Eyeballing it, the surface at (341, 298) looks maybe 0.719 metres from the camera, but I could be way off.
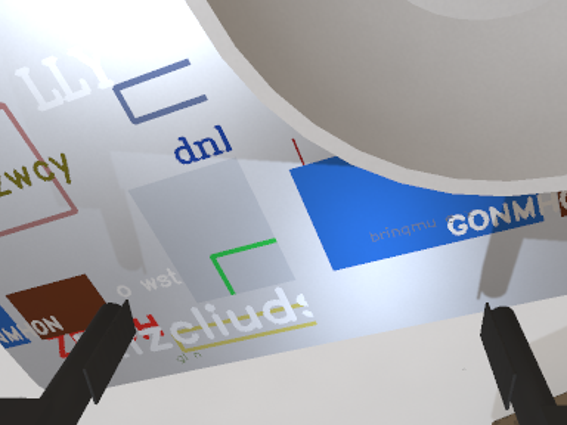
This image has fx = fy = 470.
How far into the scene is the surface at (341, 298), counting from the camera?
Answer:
The surface at (341, 298) has a depth from the camera of 0.138 metres.
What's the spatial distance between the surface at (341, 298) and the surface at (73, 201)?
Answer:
The vector from the surface at (341, 298) to the surface at (73, 201) has a length of 0.079 metres.
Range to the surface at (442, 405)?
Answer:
The depth at the surface at (442, 405) is 0.156 metres.
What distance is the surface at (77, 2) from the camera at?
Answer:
Relative to the camera, the surface at (77, 2) sits at a depth of 0.105 metres.
